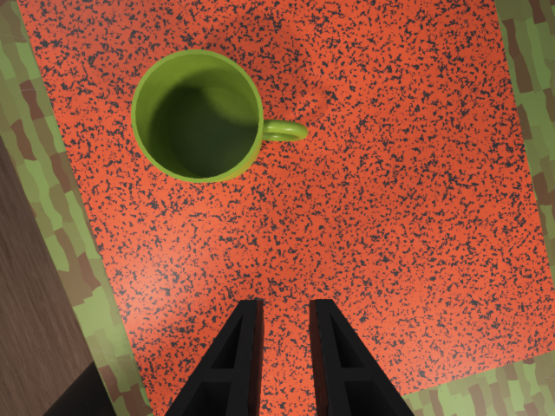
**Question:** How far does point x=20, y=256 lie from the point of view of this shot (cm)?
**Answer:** I'd say 125.2 centimeters.

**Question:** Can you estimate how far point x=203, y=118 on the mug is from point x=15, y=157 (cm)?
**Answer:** They're about 17.9 centimeters apart.

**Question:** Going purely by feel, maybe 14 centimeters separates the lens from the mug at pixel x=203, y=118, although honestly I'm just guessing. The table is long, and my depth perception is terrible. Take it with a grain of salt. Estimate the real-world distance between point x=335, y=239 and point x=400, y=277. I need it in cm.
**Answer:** They're about 7.7 centimeters apart.

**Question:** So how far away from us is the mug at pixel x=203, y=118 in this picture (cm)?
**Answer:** Maybe 32.5 centimeters.

